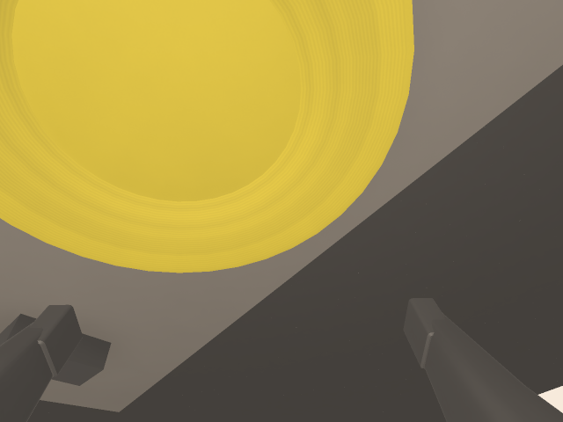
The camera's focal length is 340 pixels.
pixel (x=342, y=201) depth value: 21 centimeters
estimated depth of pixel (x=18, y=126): 17 centimeters
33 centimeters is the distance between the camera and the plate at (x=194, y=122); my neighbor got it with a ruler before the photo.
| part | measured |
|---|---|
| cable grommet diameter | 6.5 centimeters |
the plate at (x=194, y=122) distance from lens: 33 centimeters
